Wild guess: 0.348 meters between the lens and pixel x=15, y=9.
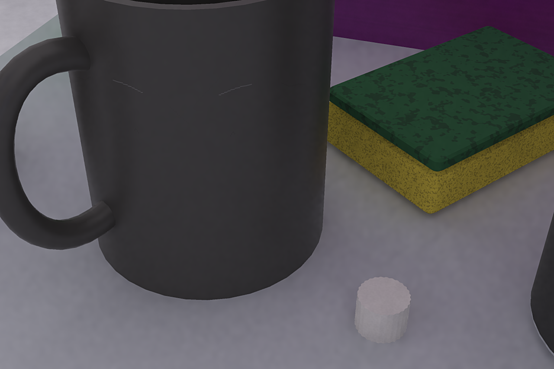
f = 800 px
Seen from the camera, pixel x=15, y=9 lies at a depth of 2.052 meters.
